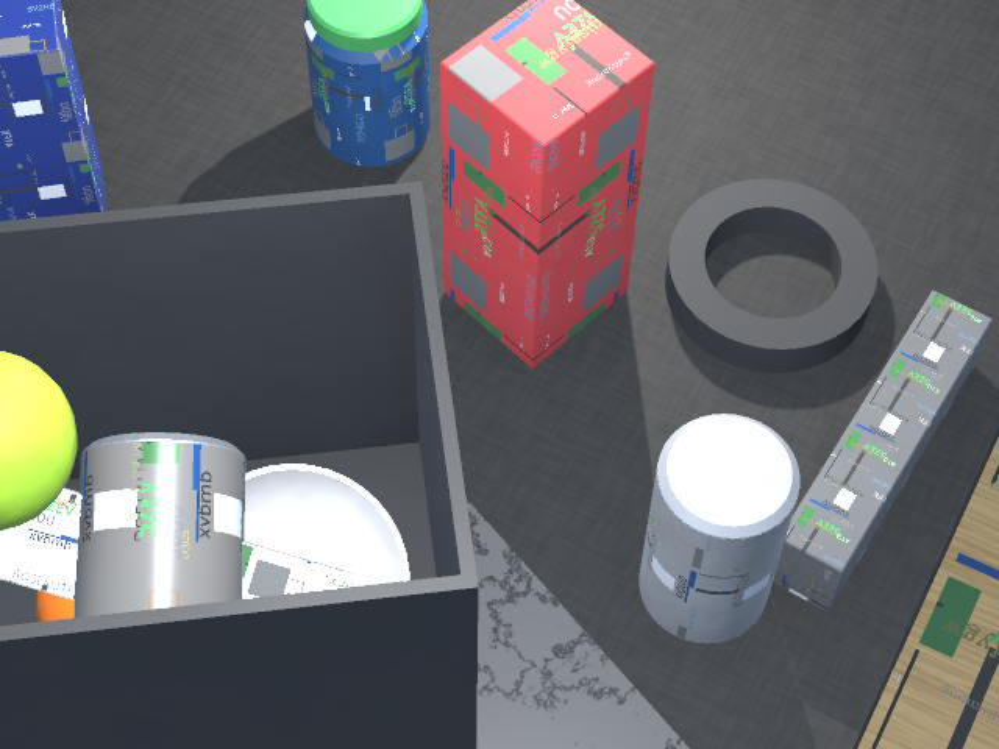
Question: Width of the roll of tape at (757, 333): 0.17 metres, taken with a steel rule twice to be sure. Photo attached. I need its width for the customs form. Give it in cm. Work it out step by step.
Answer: Real span = 17.0 cm (as stated)
So the width is 17.0 cm.
